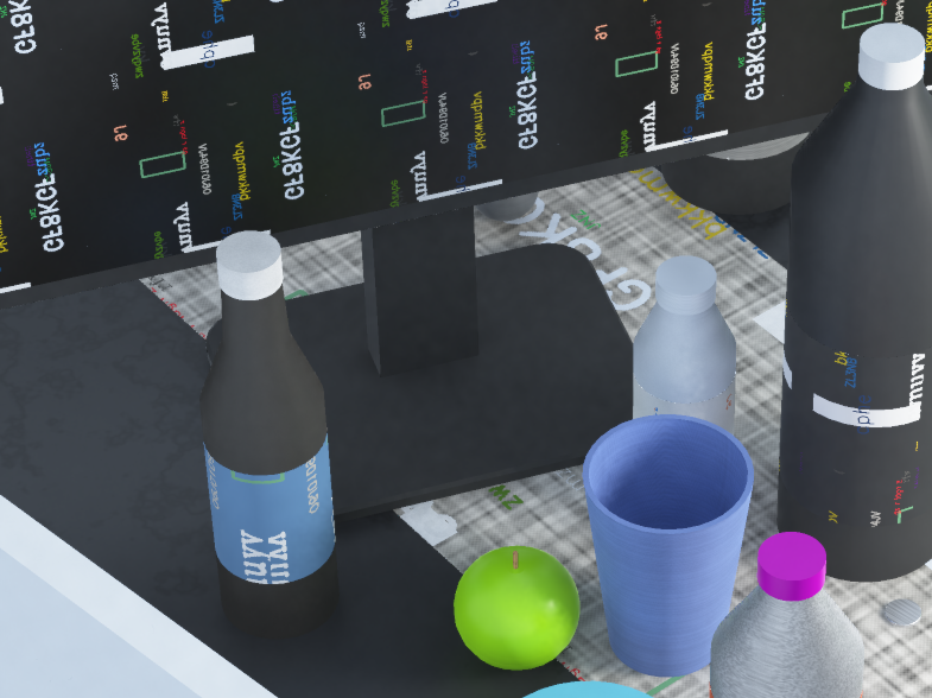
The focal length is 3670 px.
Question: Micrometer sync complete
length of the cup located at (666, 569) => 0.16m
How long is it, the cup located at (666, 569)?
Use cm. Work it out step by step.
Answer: Physical size = 16.0 cm (as stated)
So the length is 16.0 cm.
